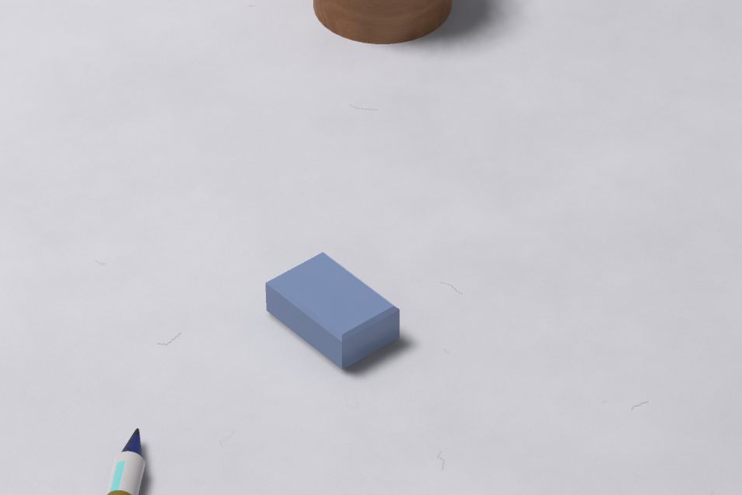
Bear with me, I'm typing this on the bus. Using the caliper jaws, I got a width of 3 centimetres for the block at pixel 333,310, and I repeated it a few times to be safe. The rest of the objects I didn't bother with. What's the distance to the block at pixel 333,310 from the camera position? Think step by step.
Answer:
Real size = 3.0 cm (from the question)
Opposite edges: (307, 341), (357, 278)
Size in pixels = sqrt((357 - 307)^2 + (341 - 278)^2) = 80 px
Focal length ≈ 3050 px
Depth = focal length * real size / size in pixels = 3050 * 3.0 / 80 = 114.4 cm
